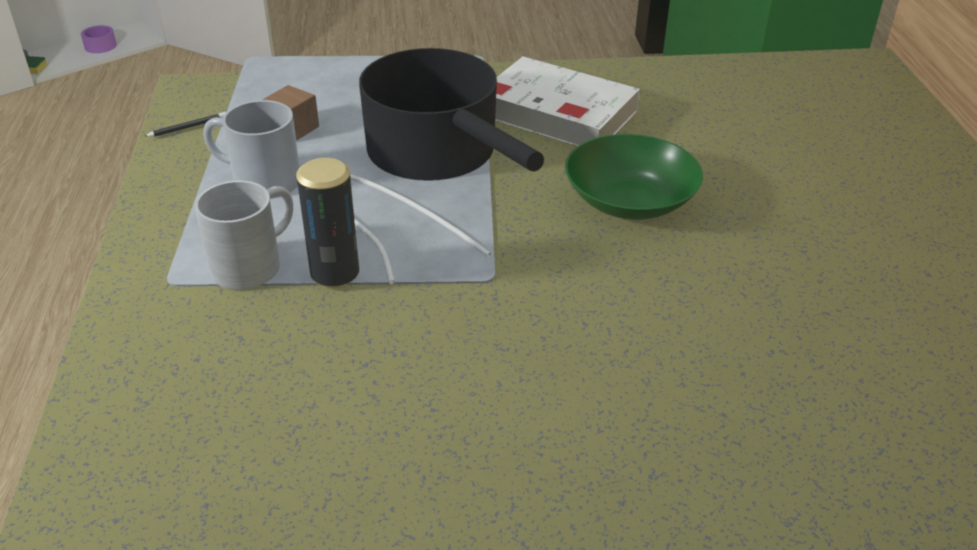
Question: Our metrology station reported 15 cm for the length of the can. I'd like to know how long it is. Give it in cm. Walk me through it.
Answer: Real size = 15.0 cm (as stated)
There's nothing to calculate: the length is 15.0 cm.
